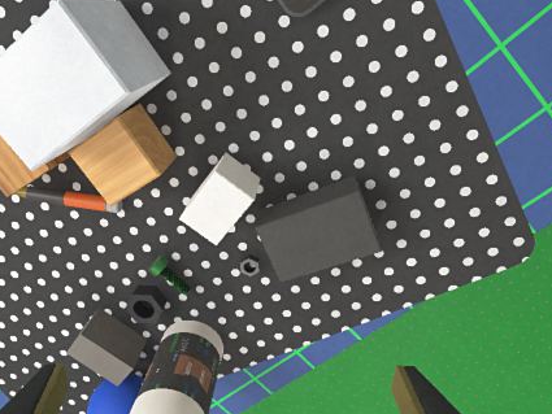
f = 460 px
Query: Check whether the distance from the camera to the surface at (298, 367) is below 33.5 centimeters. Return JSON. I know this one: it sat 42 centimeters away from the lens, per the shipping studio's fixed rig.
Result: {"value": false}
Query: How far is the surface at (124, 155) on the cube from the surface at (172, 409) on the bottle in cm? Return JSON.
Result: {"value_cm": 18.1}
